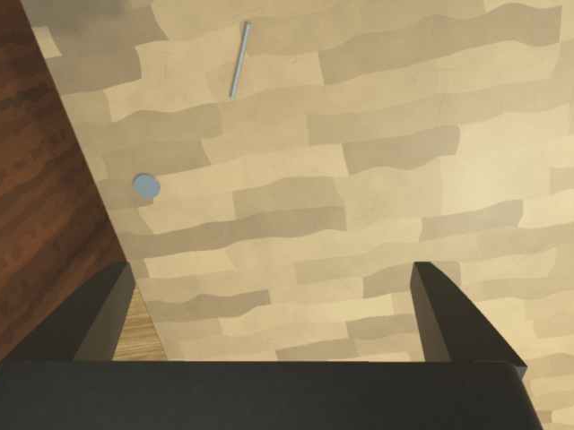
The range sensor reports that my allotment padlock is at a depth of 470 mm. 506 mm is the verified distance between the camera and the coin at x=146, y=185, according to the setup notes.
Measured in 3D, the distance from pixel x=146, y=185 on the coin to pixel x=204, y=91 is 120 mm.
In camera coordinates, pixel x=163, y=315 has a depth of 587 mm.
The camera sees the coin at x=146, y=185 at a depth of 506 mm.
